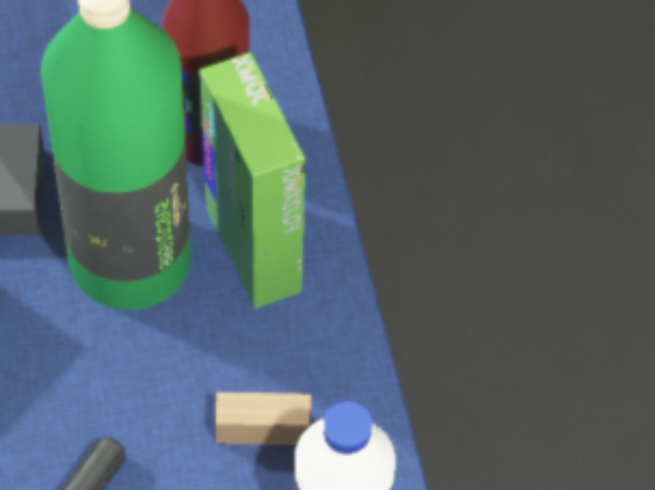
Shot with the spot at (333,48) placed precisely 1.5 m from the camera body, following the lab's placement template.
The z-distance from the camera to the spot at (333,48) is 1.5 m.
